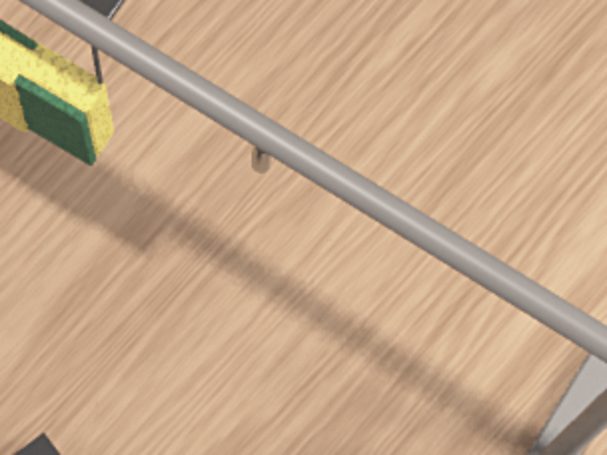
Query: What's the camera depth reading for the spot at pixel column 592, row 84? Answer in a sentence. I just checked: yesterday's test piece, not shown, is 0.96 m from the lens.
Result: The camera is separated from the spot at pixel column 592, row 84 by 1.69 m.
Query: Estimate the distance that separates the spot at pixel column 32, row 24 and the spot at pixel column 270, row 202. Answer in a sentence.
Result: Taking depth into account, the spot at pixel column 32, row 24 and the spot at pixel column 270, row 202 are 0.21 m apart.
